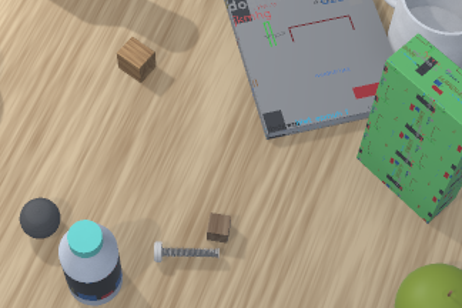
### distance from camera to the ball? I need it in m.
Somewhere near 0.992 meters.

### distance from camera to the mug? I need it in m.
The depth is 1.137 meters.

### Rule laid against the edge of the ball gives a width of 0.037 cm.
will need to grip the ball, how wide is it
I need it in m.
It looks closer to 0.037 meters, so I'd double-check that 0.037 cm.

